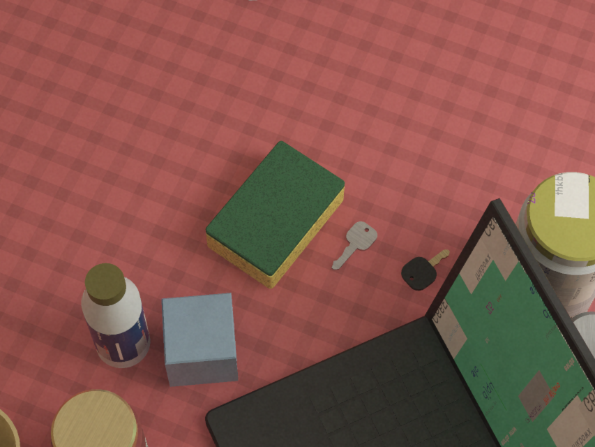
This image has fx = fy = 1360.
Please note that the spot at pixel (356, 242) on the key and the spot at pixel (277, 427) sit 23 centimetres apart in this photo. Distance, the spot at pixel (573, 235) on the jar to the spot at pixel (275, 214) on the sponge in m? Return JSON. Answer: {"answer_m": 0.334}
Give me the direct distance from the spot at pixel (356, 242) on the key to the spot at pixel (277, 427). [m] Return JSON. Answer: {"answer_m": 0.23}
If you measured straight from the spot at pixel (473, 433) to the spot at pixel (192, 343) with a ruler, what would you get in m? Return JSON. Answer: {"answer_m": 0.3}
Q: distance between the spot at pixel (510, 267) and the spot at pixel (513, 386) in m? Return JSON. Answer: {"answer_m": 0.134}
